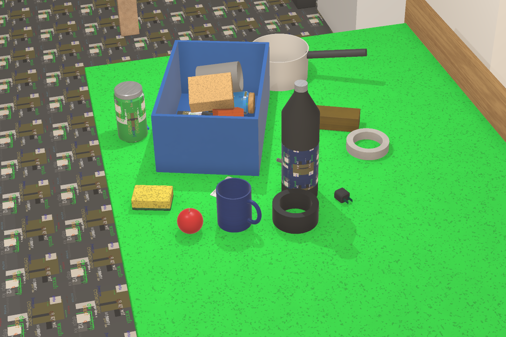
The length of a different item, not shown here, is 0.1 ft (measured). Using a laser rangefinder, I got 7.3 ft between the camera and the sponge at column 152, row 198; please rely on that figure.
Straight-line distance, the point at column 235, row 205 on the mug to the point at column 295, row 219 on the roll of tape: 0.5 ft.
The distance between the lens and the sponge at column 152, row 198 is 7.3 ft.
